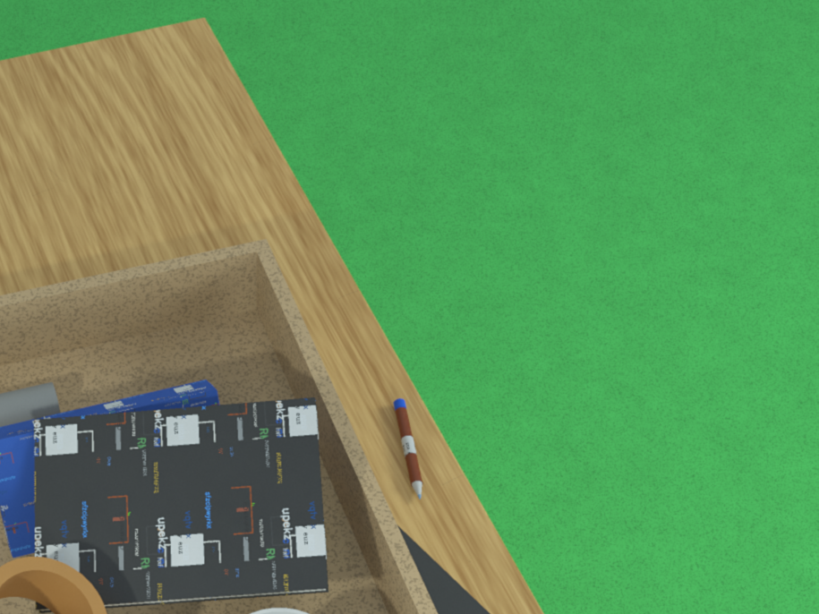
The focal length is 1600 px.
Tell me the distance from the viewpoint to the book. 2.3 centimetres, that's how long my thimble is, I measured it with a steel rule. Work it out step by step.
Real span ≈ 21.5 cm
Edge pixels: (35, 515), (321, 494)
Span in pixels = sqrt((321 - 35)^2 + (515 - 494)^2) = 287 px
Depth = focal length * real span / span in pixels = 1600 * 21.5 / 287 = 119.9 cm
